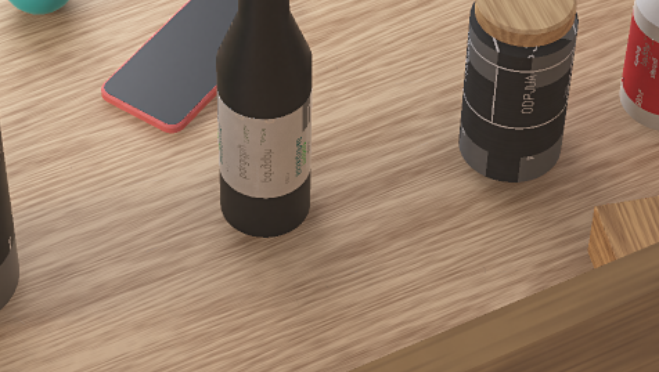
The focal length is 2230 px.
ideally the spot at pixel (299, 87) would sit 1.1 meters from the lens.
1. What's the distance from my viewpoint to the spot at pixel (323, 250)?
1.46 meters
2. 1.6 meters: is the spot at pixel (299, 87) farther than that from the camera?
Nope
